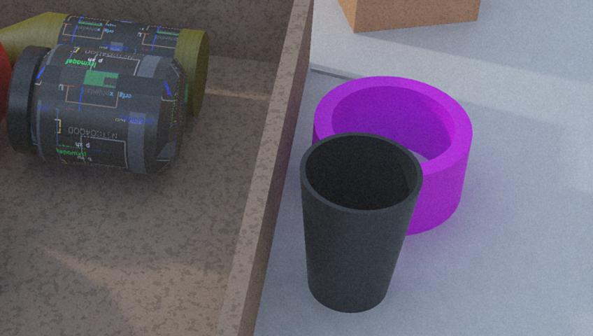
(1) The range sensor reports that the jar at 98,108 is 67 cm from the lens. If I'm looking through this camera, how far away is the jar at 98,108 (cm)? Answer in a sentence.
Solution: The depth is 67 cm.
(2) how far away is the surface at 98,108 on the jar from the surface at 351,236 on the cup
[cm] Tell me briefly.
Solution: 16.1 cm
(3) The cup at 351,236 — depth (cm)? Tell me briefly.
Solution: Depth: 60.6 cm.
